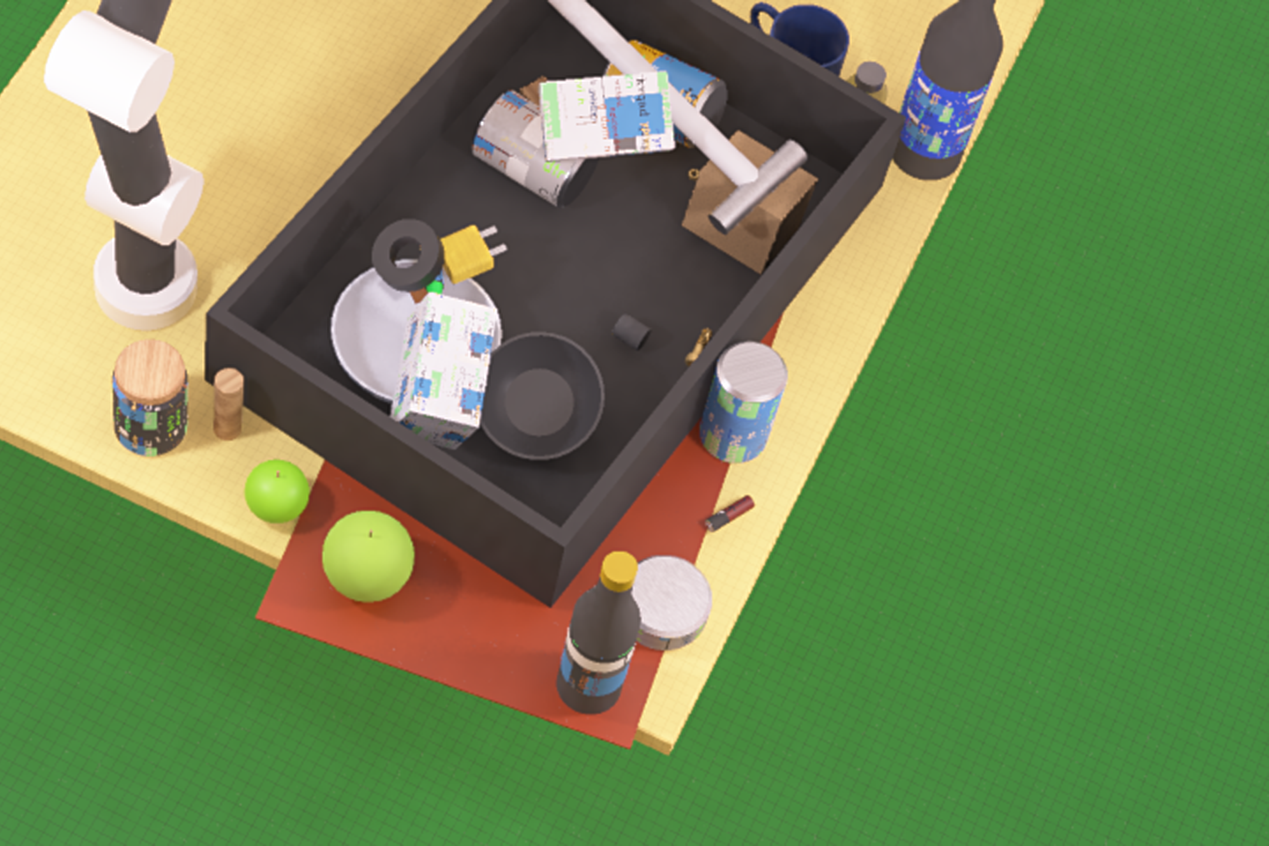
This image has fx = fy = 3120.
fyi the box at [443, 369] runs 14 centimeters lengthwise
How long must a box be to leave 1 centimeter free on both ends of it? 16 centimeters
